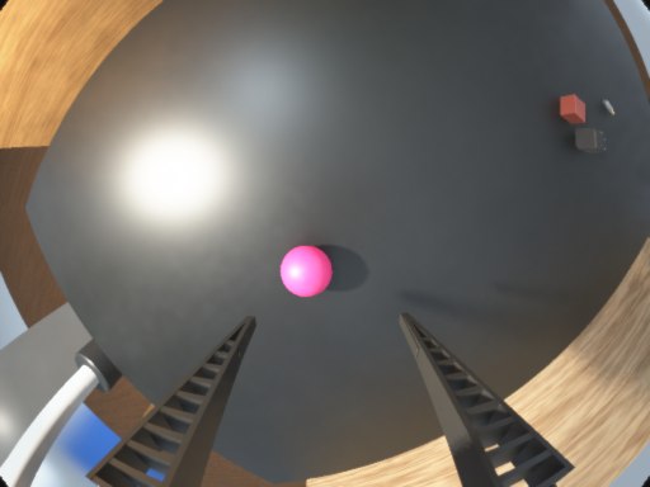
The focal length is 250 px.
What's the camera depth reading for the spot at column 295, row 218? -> 20.2 centimeters.
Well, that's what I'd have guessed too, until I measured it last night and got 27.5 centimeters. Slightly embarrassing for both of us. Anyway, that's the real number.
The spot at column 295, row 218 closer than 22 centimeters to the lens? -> No.
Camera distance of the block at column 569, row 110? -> 20.6 centimeters.
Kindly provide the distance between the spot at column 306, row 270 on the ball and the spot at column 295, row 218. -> 6.8 centimeters.
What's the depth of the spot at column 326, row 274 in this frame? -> 24.6 centimeters.
